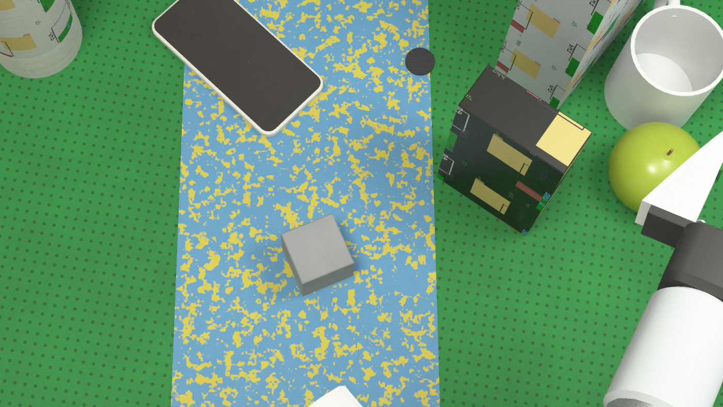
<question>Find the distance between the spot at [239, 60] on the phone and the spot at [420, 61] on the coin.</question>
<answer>Approximately 0.15 metres.</answer>
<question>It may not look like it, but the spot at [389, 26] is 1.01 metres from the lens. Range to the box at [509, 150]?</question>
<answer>Approximately 0.83 metres.</answer>
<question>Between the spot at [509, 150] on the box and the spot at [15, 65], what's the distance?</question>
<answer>Approximately 0.42 metres.</answer>
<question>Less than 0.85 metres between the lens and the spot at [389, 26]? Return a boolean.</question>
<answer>False</answer>
